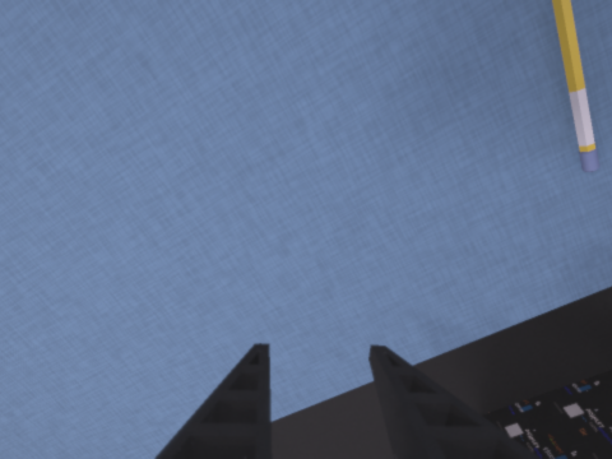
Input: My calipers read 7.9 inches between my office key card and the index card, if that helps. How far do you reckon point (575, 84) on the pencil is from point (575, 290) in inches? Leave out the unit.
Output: 5
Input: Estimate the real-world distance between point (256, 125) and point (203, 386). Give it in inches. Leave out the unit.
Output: 7.7
